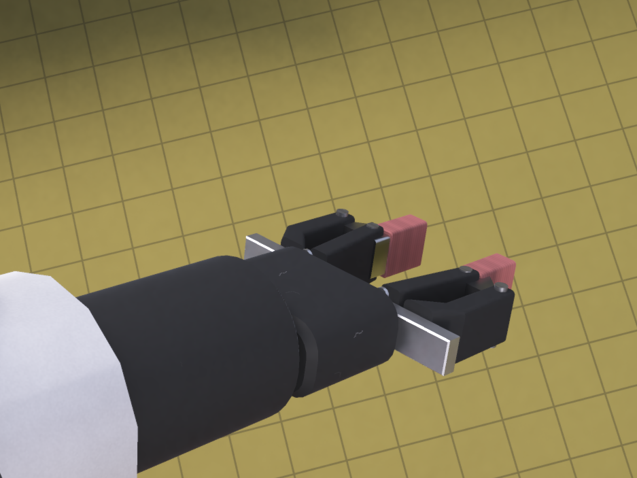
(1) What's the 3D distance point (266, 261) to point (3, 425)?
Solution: Straight line: 136 mm.
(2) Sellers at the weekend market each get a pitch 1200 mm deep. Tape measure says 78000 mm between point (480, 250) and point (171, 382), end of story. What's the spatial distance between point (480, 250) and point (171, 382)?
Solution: That 78000 mm doesn't fit this picture. I'd estimate 351 mm.
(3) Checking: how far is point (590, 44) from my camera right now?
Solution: Roughly 692 mm from the viewpoint.
